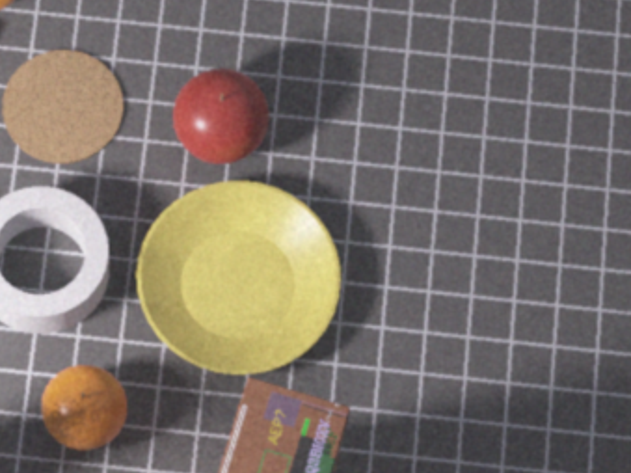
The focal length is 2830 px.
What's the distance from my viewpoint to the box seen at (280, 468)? About 2.11 meters
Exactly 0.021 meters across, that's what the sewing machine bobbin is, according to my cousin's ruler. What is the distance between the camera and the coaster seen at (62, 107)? About 2.41 meters
